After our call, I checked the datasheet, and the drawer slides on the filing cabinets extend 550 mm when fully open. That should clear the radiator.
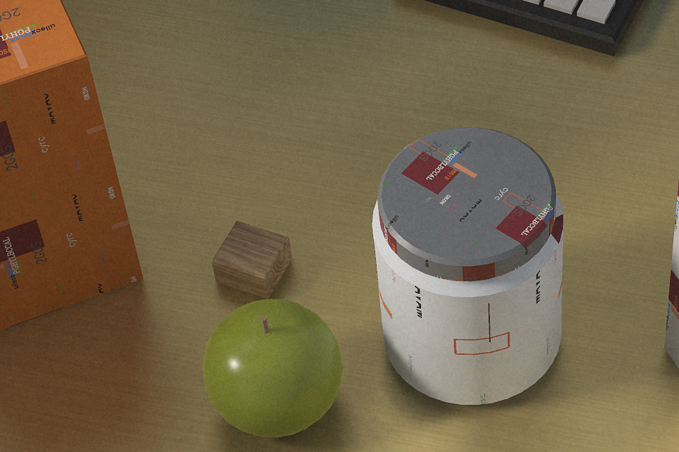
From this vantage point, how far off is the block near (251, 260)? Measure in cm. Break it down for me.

True span: about 3.3 cm
Endpoints: (219, 248), (284, 270)
Span in the image = sqrt((284 - 219)^2 + (270 - 248)^2) = 69 px
Focal length: about 2100 px
Distance = focal length * true span / span in the image = 2100 * 3.3 / 69 = 100.4 cm
